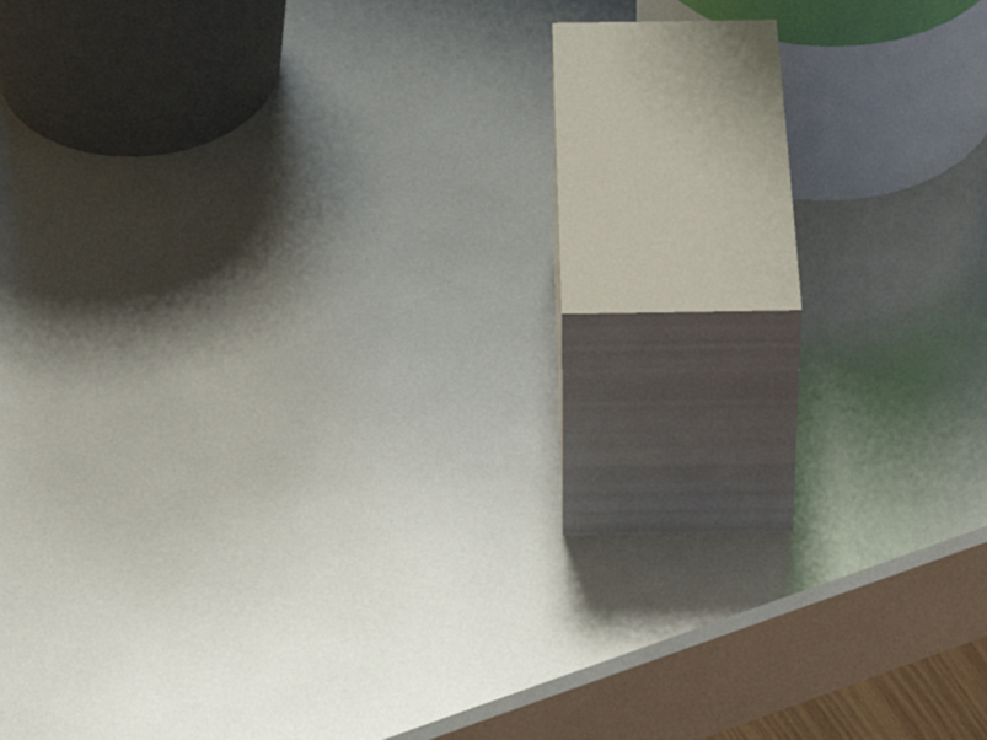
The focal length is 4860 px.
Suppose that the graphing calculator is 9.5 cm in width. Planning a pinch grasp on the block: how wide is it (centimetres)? 4.4 cm
